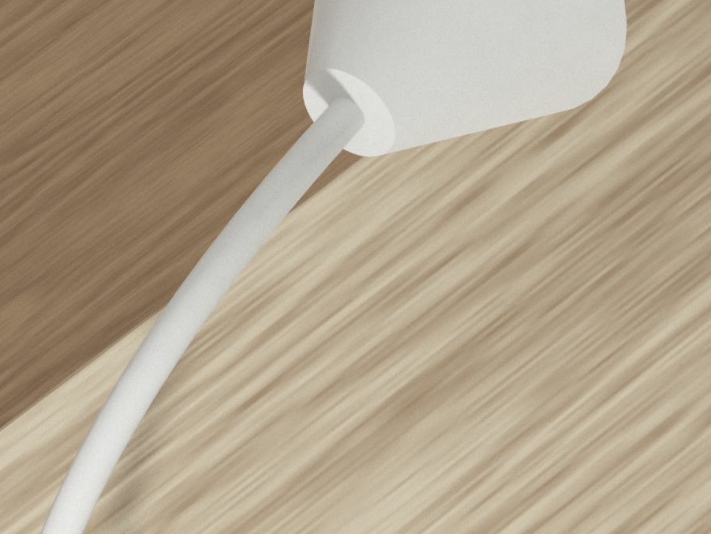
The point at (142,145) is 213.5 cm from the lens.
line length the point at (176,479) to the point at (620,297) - 24.3 cm
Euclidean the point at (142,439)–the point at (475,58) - 42.7 cm
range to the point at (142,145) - 213.5 cm
